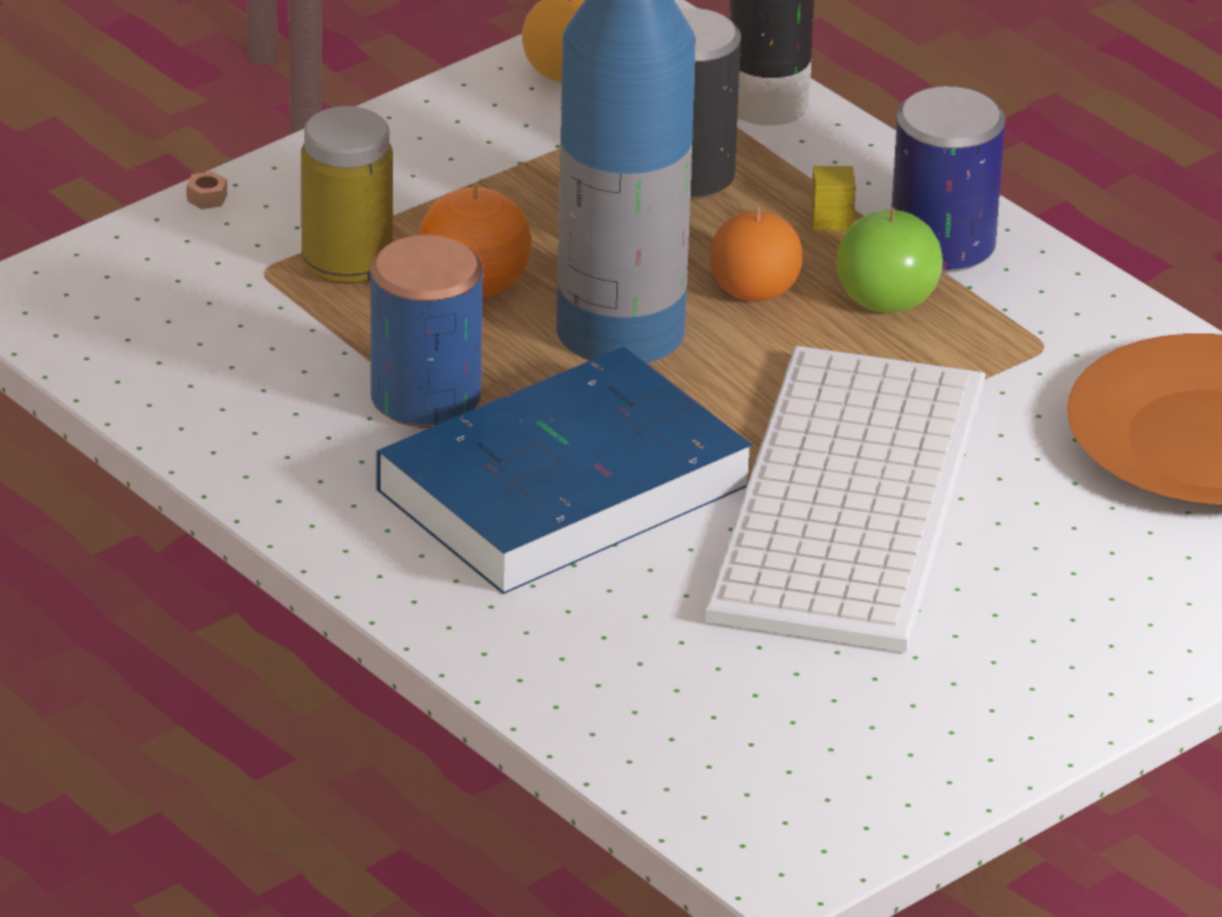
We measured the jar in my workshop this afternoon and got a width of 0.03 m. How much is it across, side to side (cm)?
3 centimeters wide.
